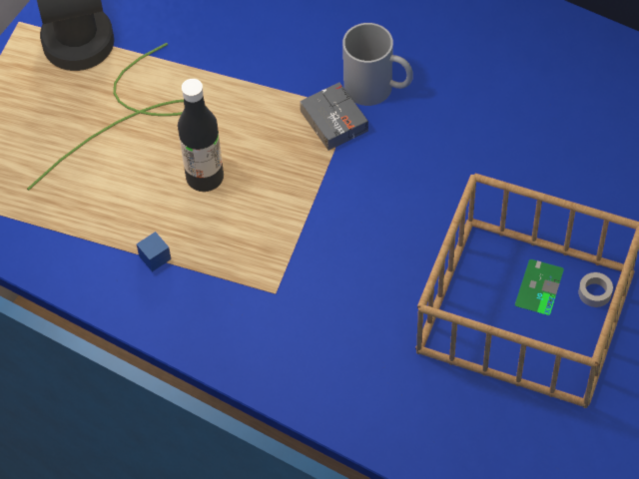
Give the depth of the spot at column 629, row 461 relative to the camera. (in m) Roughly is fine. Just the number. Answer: 2.5
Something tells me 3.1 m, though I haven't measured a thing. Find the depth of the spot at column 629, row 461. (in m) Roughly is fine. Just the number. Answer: 2.5
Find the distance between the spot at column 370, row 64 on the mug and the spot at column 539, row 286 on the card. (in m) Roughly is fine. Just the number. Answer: 0.4
